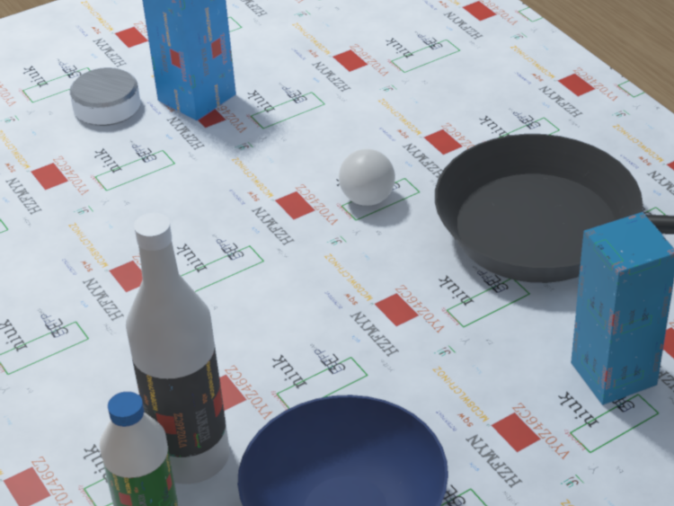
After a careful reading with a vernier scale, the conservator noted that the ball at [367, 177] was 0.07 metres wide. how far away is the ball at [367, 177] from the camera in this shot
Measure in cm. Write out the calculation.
Real size = 7.0 cm (your figure)
Opposite edges: (339, 177), (394, 177)
Size in pixels = 394 - 339 = 55 px
Focal length ~ 1440 px
Depth = focal length * real size / size in pixels = 1440 * 7.0 / 55 = 183.3 cm
